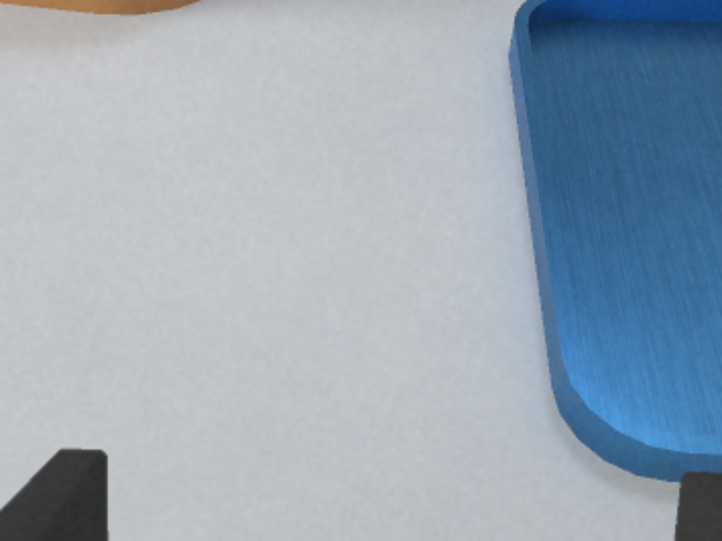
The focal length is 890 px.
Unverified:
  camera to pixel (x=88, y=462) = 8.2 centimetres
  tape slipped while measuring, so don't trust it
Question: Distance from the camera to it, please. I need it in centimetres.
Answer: 10.1 centimeters

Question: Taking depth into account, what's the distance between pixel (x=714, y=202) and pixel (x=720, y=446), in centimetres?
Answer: 7.5 centimeters

